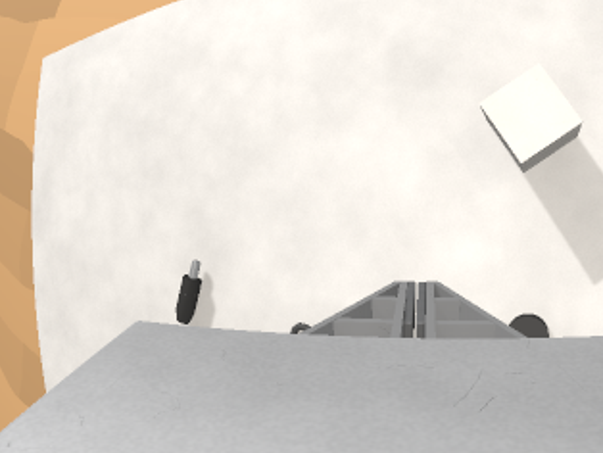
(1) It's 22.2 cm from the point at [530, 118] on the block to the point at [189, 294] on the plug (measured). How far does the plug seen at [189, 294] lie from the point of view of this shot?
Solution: Approximately 31.2 cm.
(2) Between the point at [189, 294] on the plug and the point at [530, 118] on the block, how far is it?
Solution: 22.2 cm.
